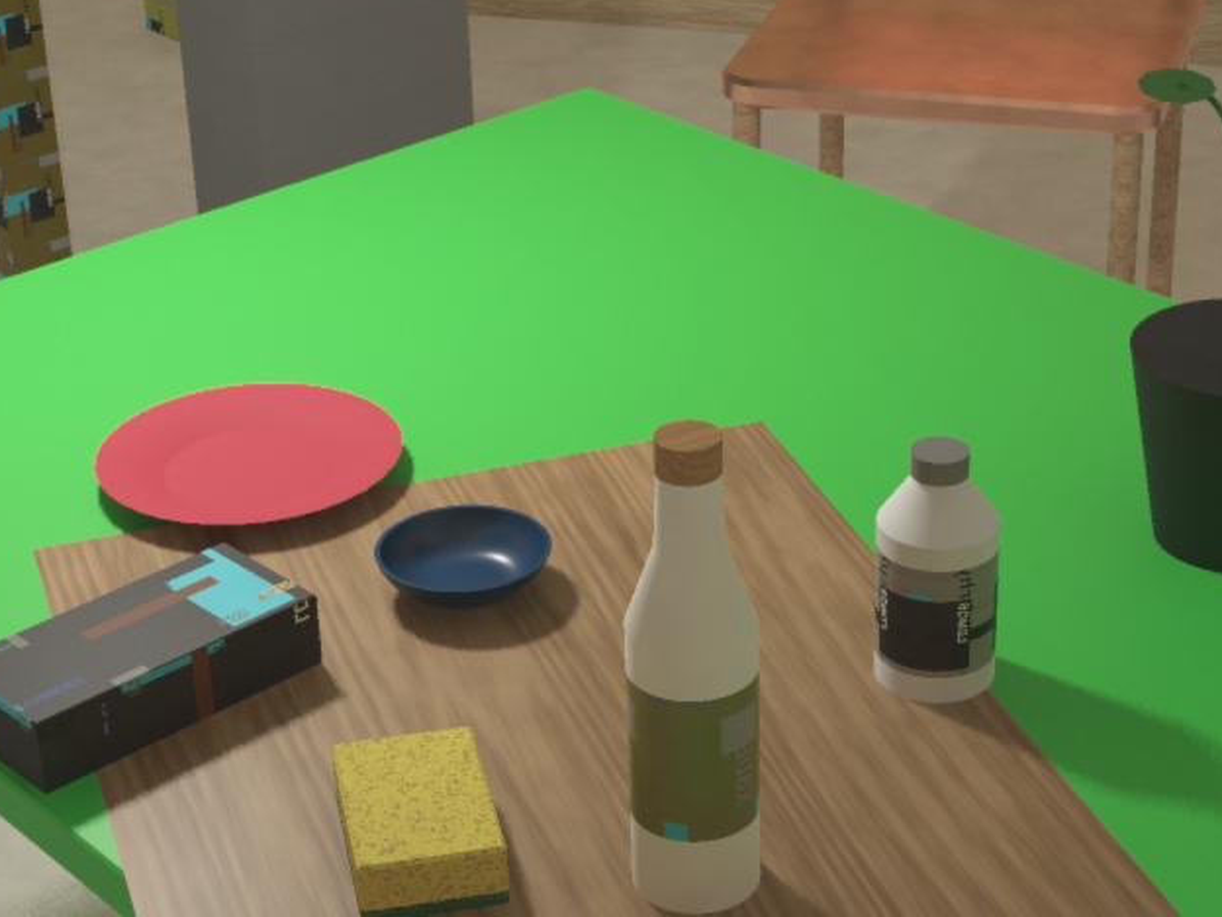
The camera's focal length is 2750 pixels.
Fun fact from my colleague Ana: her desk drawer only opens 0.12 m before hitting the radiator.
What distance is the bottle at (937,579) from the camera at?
roughly 1.38 m
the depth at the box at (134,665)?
roughly 1.39 m
